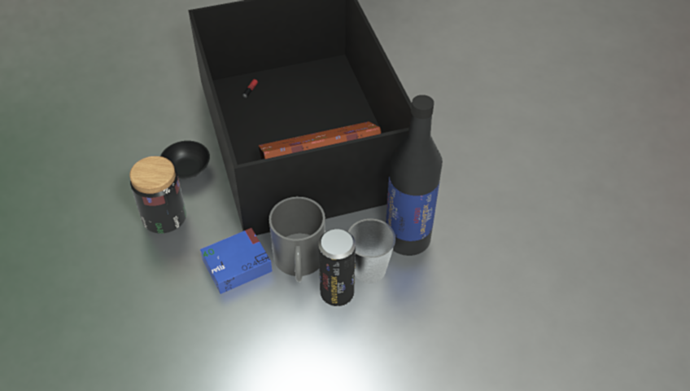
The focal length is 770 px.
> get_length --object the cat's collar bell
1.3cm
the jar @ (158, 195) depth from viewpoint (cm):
119.5
